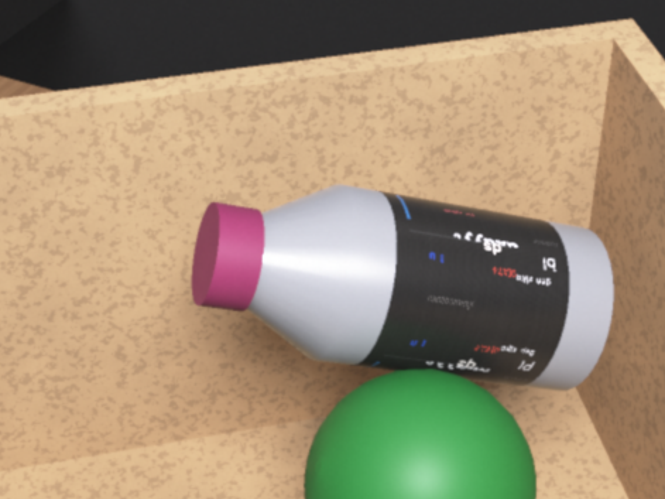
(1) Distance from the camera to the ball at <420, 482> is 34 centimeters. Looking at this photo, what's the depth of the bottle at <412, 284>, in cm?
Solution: 36.3 centimeters
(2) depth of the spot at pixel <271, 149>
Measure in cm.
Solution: 45.2 centimeters
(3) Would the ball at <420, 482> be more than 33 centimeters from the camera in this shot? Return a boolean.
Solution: True
